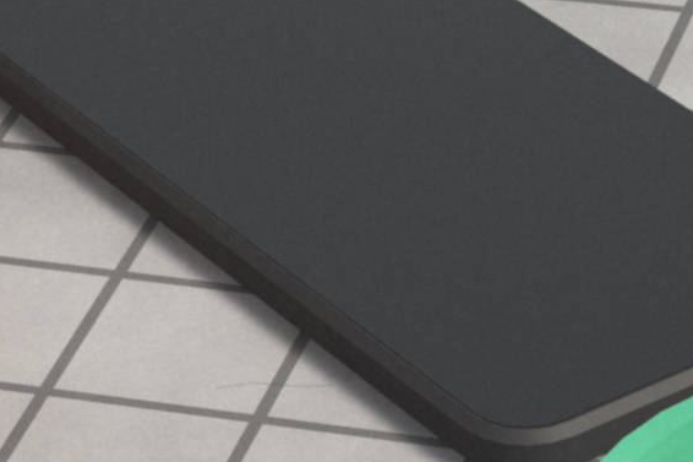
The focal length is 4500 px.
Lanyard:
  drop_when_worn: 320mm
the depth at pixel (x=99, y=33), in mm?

719mm

